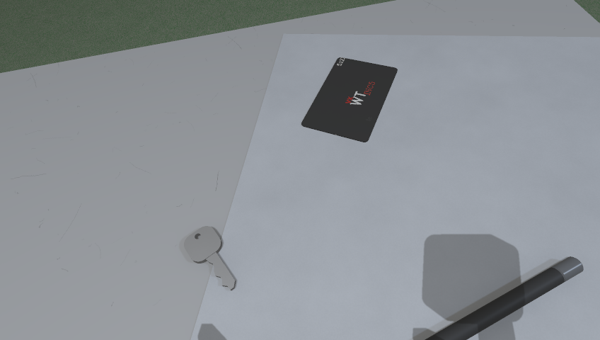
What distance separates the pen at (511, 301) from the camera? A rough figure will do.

Somewhere near 19cm.

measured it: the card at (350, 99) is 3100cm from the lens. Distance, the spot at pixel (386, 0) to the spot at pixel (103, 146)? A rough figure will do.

Looks like 188cm.

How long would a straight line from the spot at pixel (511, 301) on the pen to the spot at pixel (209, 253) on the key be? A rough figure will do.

My estimate is 17cm.

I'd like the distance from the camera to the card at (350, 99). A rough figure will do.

That 3100cm doesn't fit this picture. I'd estimate 30cm.

